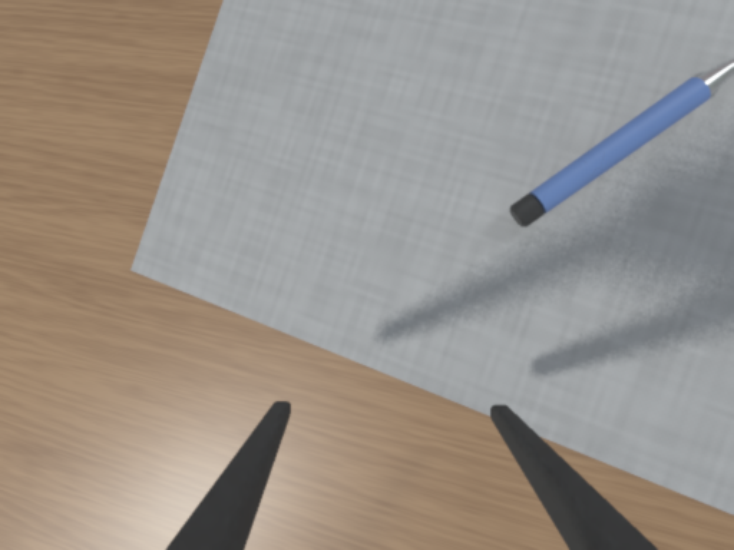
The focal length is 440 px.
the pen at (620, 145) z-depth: 14cm
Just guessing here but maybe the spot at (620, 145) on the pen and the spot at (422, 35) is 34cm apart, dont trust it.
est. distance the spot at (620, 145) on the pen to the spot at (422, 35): 8.1cm
